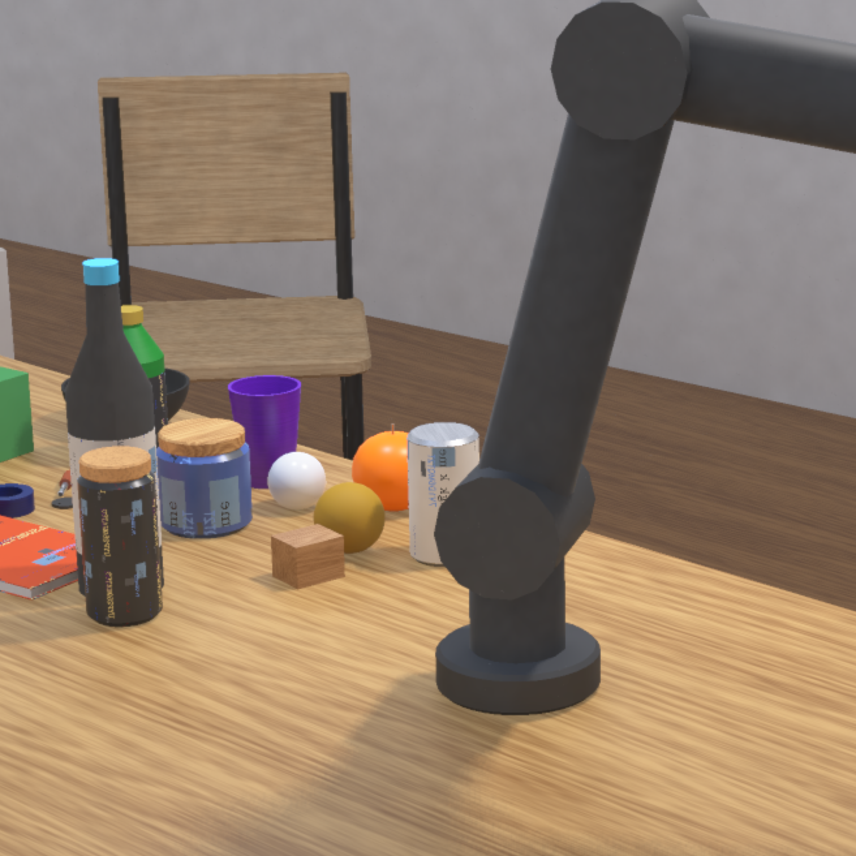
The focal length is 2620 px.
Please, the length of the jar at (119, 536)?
16 cm
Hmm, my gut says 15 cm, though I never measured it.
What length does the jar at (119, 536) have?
16 cm
